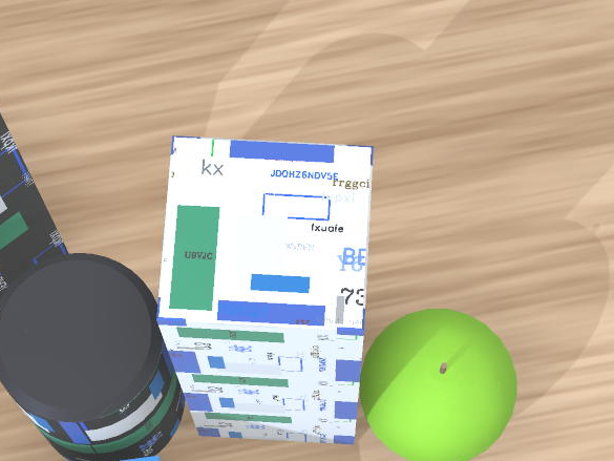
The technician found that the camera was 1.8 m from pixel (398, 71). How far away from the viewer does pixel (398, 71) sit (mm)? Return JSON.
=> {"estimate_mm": 1800}
